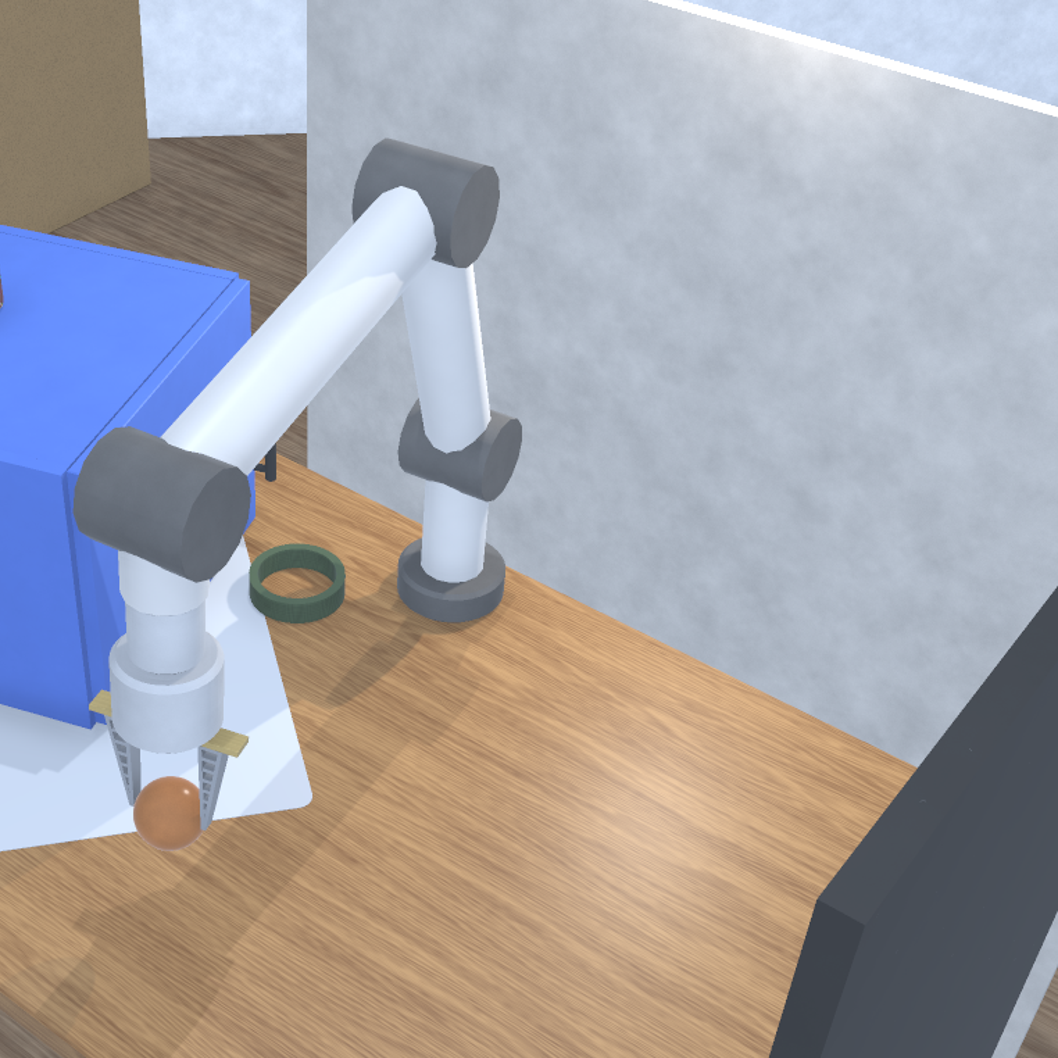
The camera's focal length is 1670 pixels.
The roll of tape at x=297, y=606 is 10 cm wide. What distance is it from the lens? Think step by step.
Actual span: about 10.0 cm, as given
Edges: (249, 583), (345, 583)
Span in pixels = 345 - 249 = 96 px
Distance = focal length * actual span / span in pixels = 1670 * 10.0 / 96 = 174.0 cm
